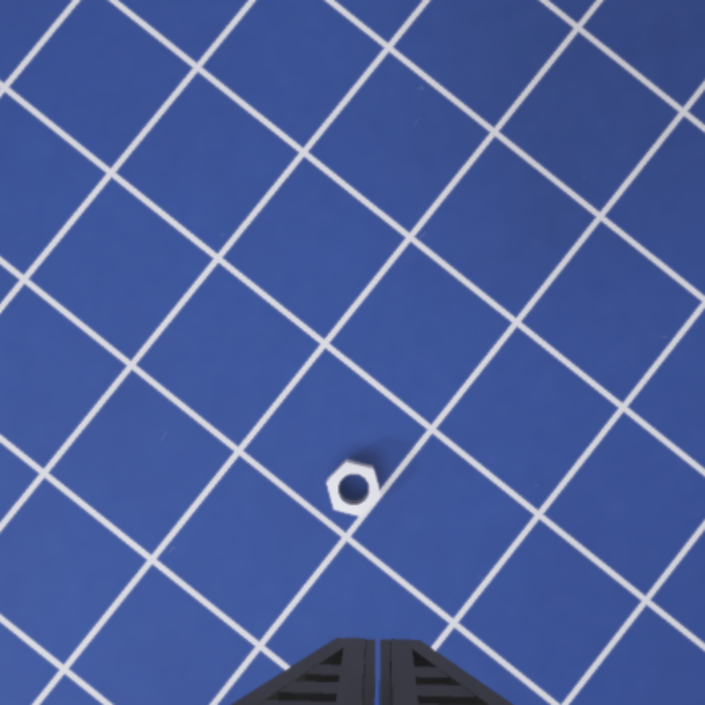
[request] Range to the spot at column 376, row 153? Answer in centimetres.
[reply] 31.1 cm
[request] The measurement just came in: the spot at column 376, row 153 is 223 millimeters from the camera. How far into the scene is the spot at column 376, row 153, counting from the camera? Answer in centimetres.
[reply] 22.3 cm
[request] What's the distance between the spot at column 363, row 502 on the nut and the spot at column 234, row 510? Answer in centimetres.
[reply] 3.9 cm
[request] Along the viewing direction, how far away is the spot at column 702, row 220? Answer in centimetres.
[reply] 22.3 cm
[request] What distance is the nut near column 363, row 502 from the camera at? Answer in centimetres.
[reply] 21.5 cm
